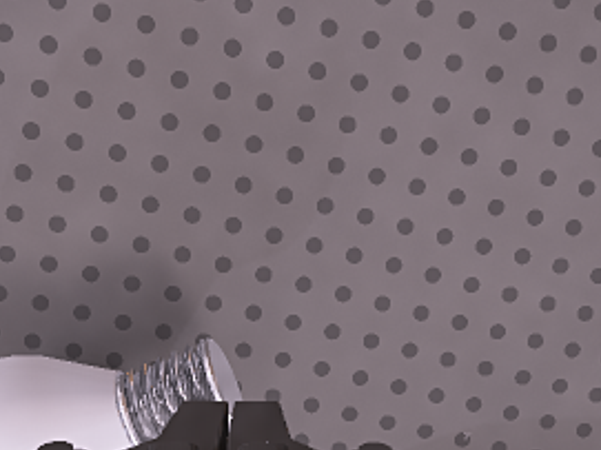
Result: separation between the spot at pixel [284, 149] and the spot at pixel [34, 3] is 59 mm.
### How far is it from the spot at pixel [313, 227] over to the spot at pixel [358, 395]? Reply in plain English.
It comes to 41 mm.

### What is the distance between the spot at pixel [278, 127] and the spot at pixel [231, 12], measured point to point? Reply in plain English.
I get 26 mm.

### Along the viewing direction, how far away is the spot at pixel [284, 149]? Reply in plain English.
Depth: 177 mm.

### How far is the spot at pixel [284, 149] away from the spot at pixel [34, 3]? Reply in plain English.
Using the given value, 59 mm.

